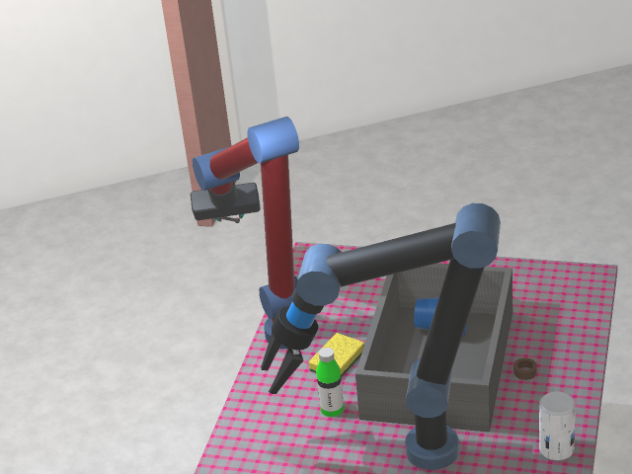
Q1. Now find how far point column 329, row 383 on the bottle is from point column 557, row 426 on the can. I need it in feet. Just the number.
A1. 1.5

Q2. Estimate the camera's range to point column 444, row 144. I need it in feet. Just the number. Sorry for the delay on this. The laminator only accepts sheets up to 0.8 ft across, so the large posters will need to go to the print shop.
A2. 16.7

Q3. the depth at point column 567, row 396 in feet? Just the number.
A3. 8.7

